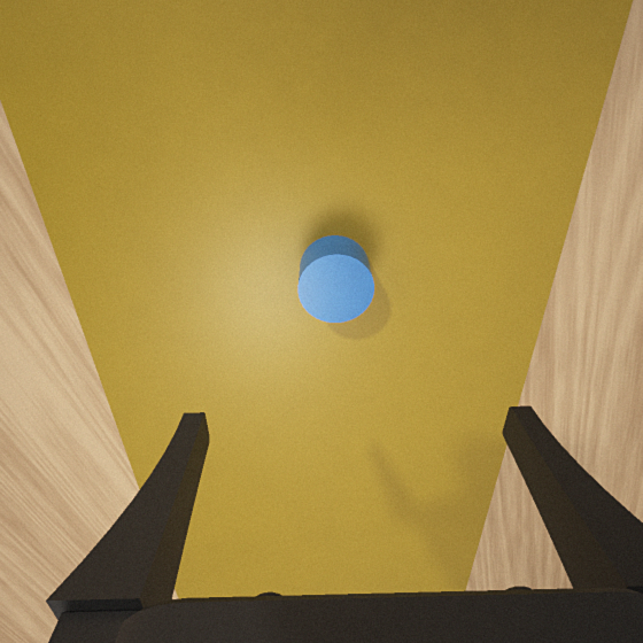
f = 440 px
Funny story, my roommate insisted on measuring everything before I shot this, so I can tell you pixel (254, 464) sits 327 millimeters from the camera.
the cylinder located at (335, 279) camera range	219 millimeters
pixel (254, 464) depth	327 millimeters
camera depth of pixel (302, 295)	224 millimeters
